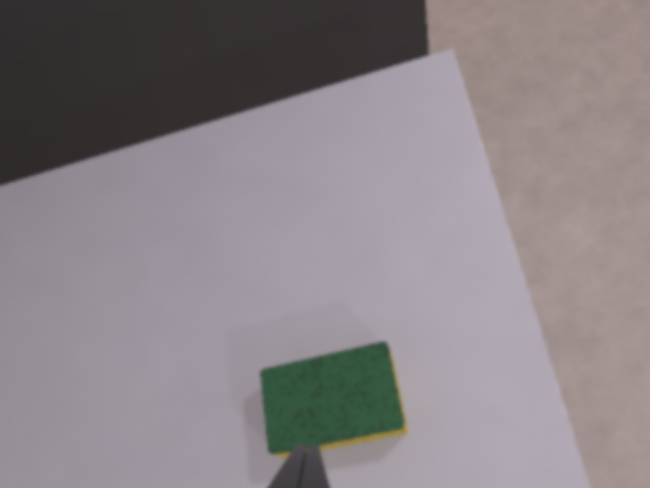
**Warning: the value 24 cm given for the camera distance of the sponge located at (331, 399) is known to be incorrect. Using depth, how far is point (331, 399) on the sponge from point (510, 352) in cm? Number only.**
13

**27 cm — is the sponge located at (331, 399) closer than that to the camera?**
nope

